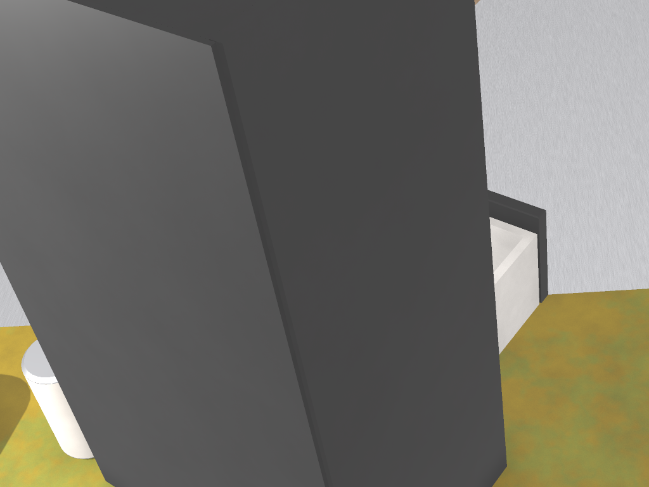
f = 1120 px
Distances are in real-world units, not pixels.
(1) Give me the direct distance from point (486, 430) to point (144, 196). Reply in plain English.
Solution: About 42.2 centimetres.
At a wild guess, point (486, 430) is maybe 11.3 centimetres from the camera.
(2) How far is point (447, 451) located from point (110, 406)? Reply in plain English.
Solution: Roughly 27.9 centimetres in a straight line.
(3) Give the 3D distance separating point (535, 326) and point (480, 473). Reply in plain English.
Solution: About 21.6 centimetres apart.
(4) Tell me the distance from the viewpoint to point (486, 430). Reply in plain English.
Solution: About 94.6 centimetres.
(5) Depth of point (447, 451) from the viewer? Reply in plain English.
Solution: 89.4 centimetres, roughly.
